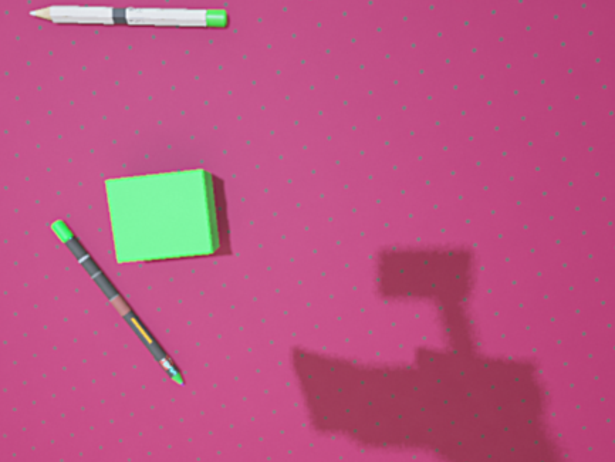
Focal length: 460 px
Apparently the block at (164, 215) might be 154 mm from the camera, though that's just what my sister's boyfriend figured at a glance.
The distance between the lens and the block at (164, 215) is 268 mm.
